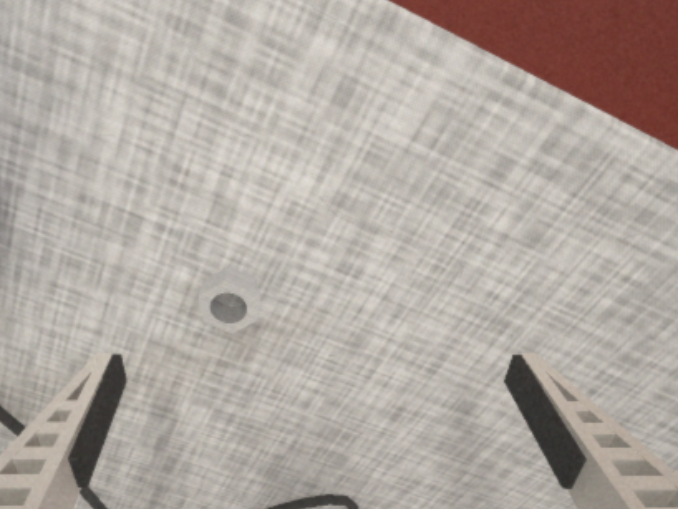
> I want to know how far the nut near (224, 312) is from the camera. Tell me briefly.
Around 0.172 m.
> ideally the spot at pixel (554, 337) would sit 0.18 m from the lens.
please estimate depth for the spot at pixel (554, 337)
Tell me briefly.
It's about 0.194 m away.
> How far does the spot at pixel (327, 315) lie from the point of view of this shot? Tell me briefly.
Around 0.181 m.
